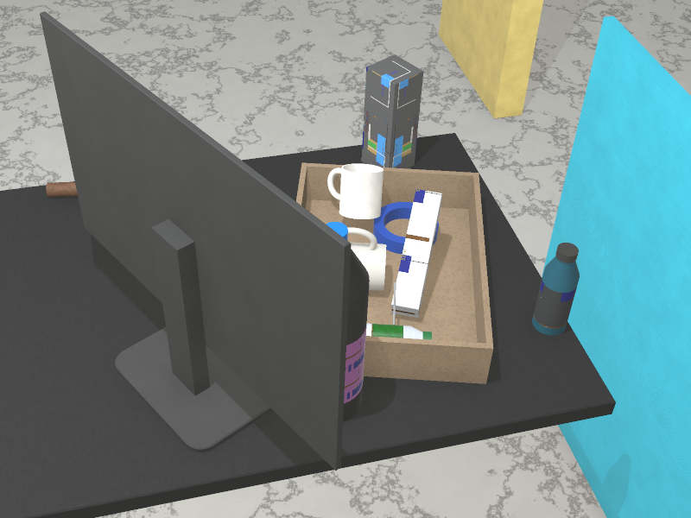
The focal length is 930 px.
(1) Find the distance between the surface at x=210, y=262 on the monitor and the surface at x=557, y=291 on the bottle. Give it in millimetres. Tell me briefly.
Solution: Around 523 mm.
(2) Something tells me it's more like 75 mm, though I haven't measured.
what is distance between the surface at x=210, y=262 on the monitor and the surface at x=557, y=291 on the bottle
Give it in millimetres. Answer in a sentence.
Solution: That's roughly 523 mm.
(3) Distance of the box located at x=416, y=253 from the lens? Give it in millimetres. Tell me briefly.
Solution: Close to 1413 mm.
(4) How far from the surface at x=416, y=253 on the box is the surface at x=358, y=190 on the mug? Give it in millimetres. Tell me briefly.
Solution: Around 158 mm, point to point.
